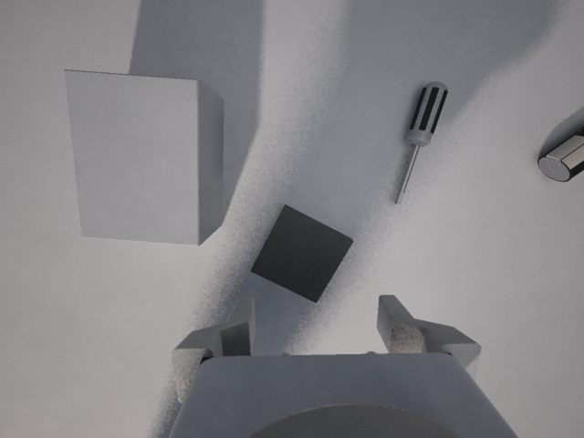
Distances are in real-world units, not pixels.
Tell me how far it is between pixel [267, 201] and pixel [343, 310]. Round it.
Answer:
13 centimeters
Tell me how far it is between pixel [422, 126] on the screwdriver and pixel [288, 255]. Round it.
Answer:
15 centimeters
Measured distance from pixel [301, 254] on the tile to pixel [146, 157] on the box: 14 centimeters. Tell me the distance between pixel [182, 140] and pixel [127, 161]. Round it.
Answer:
4 centimeters
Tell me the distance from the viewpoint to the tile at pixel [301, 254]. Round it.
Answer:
24 centimeters
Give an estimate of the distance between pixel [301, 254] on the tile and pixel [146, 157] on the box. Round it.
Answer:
14 centimeters
